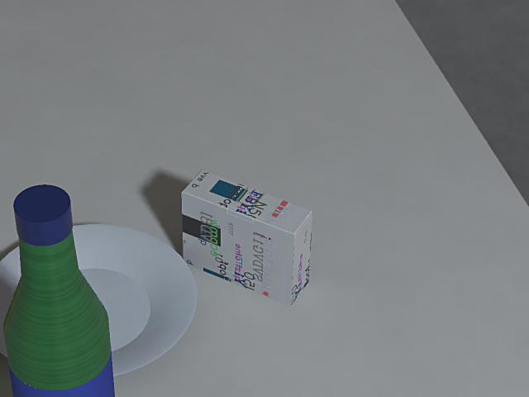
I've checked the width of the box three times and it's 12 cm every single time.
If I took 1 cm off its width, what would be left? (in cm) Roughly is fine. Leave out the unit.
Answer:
11
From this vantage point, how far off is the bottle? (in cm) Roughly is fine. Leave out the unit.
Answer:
95
